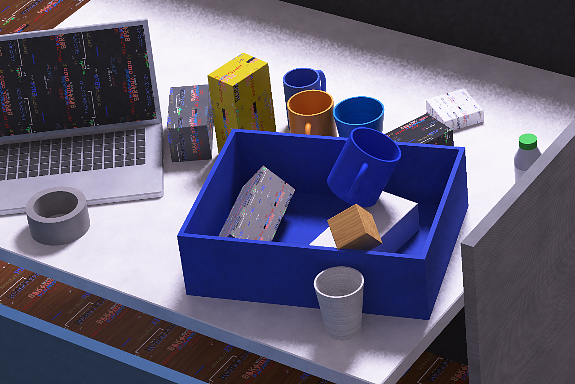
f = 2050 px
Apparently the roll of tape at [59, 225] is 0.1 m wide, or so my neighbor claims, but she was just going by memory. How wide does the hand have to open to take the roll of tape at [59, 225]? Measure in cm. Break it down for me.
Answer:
Distance ≈ 344.0 cm
Edge pixels: (27, 222), (87, 210)
Apparent span = √((87 − 27)² + (222 − 210)²) = 61 px
Physical span = distance × apparent span ÷ focal length = 344.0 × 61 ÷ 2050 = 10.2 cm
